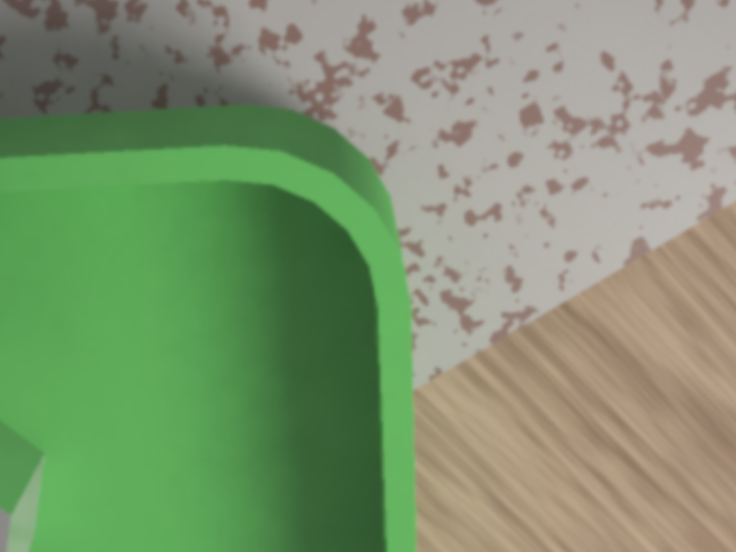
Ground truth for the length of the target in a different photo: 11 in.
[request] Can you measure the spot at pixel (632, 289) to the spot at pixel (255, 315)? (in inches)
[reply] 2.8
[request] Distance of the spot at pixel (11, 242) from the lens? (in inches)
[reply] 6.3
